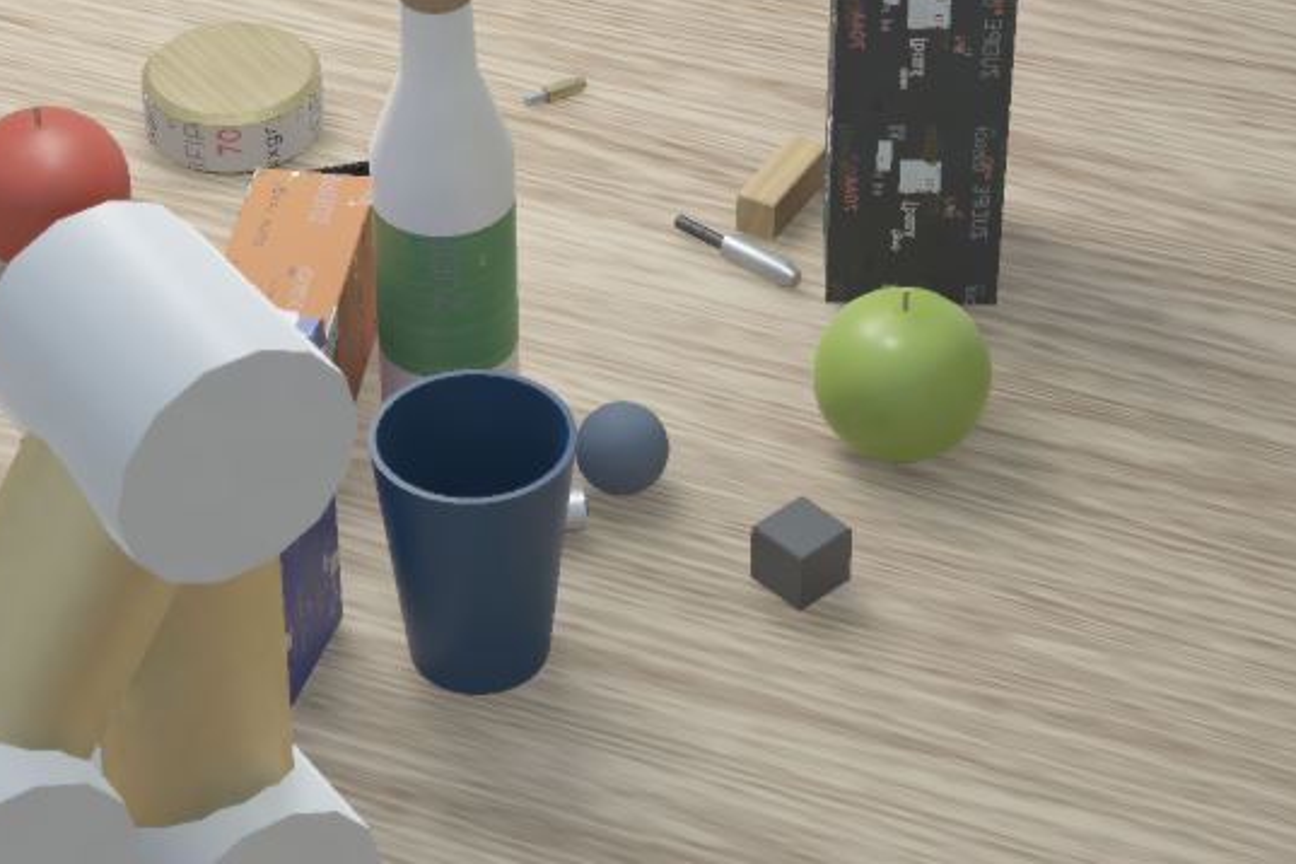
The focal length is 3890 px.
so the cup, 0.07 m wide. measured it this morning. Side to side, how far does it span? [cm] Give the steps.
Physical size ≈ 7.0 cm (from the question)
There's nothing to calculate: the width is 7.0 cm.
